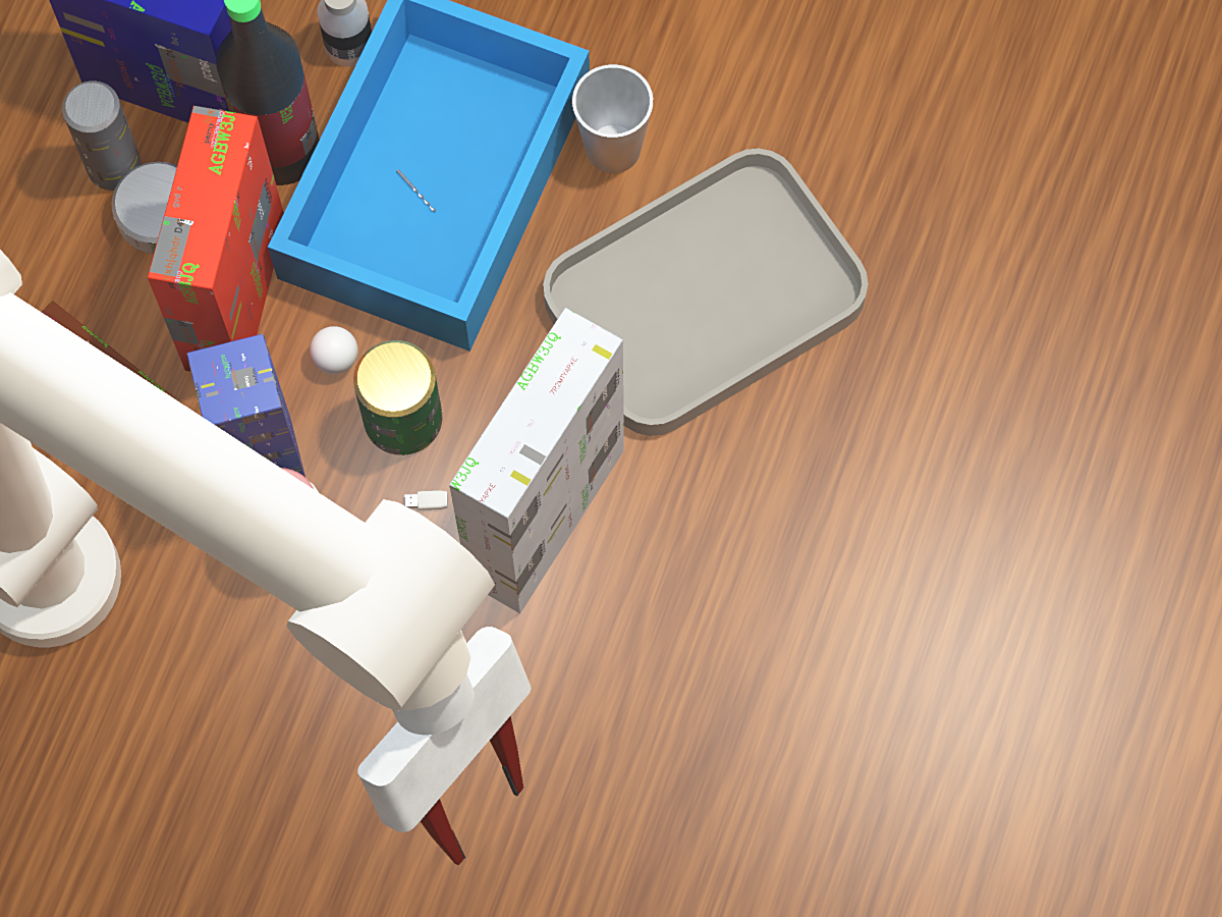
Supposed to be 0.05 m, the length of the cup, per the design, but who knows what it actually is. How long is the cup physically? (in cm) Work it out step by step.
Distance from the camera: about 267.4 cm
Edges: (612, 65), (612, 172)
Apparent size = 172 - 65 = 107 px
Focal length: about 2810 px
Physical size = distance from the camera * apparent size / focal length = 267.4 * 107 / 2810 = 10.2 cm
